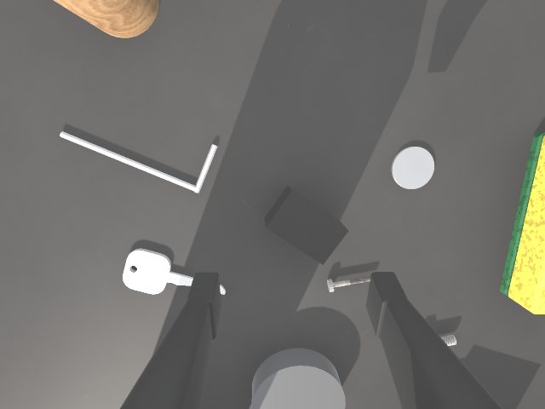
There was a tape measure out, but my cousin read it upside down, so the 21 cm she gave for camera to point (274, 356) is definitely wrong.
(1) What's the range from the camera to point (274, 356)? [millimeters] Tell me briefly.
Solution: The depth of point (274, 356) is 214 mm.
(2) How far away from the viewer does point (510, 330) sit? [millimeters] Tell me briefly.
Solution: The range from the camera to point (510, 330) is 222 mm.
